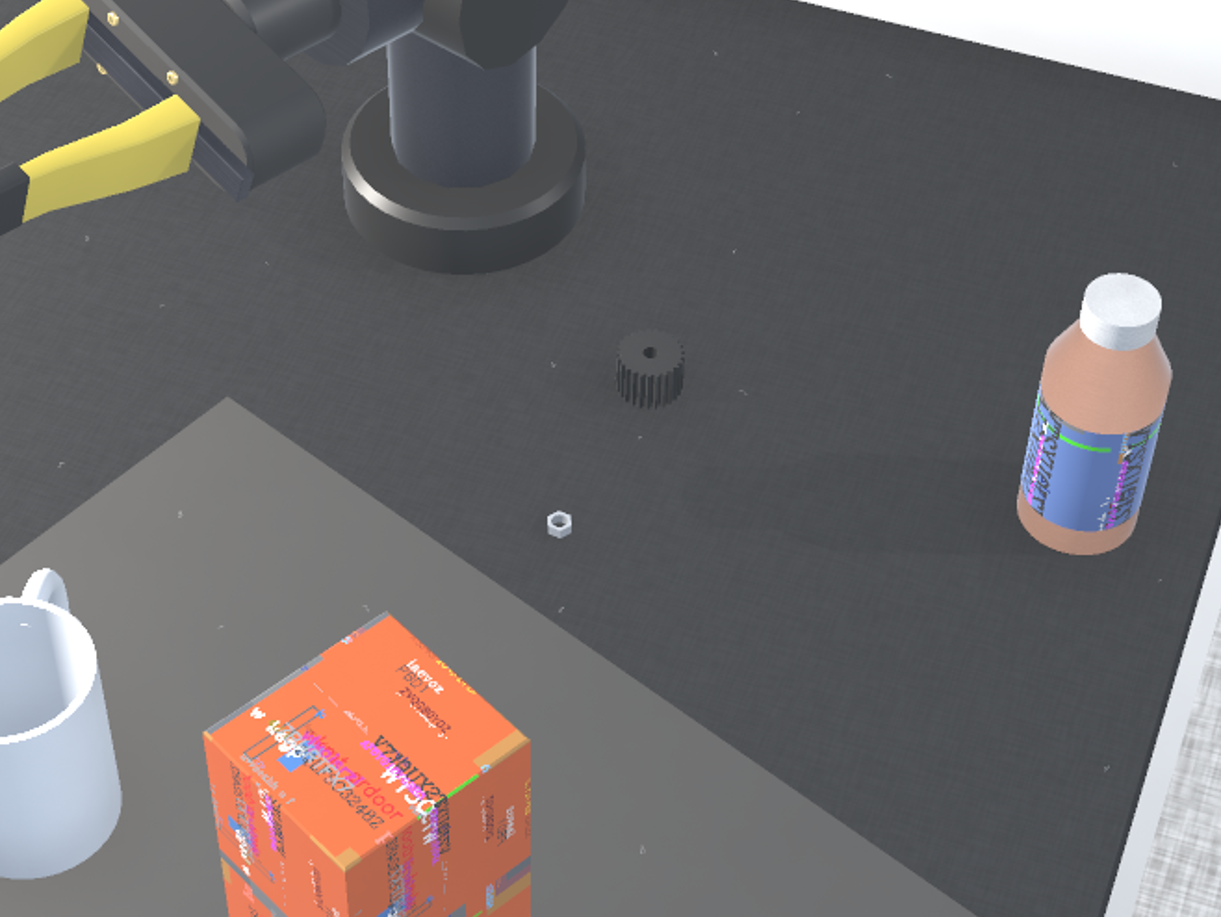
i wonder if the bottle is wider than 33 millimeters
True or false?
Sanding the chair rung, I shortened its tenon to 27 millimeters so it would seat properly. True.
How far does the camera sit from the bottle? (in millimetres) 1132
